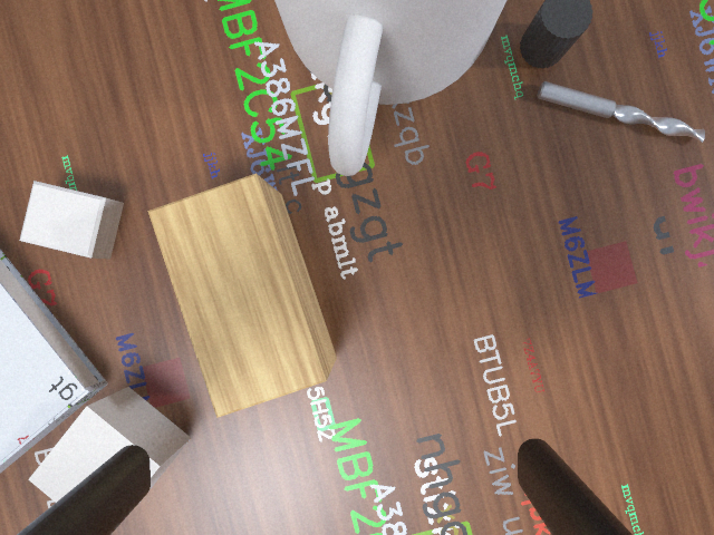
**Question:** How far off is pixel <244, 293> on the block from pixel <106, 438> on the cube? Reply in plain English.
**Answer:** Straight-line distance, pixel <106, 438> on the cube to pixel <244, 293> on the block: 73mm.

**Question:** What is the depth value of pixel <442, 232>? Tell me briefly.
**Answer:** The z-distance from the camera to pixel <442, 232> is 218mm.

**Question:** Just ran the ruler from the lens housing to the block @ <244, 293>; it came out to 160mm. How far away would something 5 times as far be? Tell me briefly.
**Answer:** That would be 800mm.

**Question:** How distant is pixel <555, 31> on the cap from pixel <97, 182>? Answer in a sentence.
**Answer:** Measured point to point, pixel <555, 31> on the cap and pixel <97, 182> are 166mm apart.

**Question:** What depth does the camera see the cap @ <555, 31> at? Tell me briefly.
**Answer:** The cap @ <555, 31> sits 176mm from the camera.

